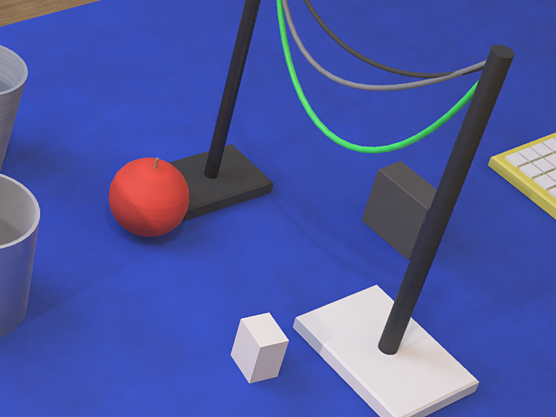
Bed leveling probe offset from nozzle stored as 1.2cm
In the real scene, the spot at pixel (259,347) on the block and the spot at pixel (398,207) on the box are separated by 23.3cm, point to point.
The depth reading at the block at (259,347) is 99.2cm.
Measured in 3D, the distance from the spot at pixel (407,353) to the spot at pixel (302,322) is 8.7cm.
